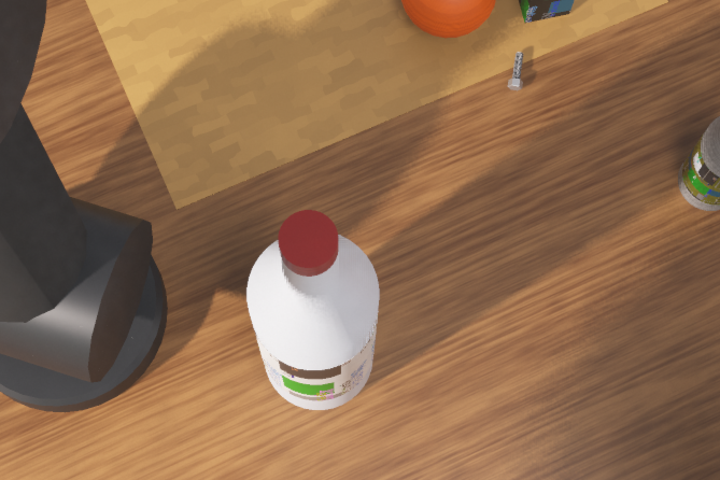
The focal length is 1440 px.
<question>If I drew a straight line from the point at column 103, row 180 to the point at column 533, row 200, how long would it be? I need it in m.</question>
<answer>0.31m</answer>
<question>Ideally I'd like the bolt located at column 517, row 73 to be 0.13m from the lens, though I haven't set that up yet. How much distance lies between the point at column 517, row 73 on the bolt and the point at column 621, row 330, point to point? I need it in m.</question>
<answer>0.203m</answer>
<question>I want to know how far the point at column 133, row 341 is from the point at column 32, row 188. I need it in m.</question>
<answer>0.275m</answer>
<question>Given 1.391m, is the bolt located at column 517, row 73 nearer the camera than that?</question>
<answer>yep</answer>
